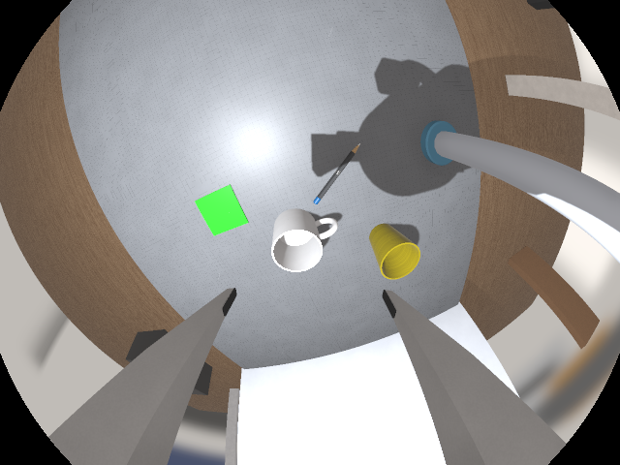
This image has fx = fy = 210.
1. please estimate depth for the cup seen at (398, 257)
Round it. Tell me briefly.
That's 39 centimetres.
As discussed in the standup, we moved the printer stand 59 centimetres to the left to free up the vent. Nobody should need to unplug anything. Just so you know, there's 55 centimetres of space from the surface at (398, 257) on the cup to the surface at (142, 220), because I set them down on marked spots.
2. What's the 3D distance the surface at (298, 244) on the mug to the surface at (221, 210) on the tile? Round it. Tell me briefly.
It comes to 16 centimetres.
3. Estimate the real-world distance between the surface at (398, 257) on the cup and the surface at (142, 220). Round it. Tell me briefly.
Based on your figure, 55 centimetres.
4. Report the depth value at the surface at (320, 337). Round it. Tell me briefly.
59 centimetres from the camera.
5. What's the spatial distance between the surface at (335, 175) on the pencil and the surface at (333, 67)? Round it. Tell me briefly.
Straight line: 19 centimetres.
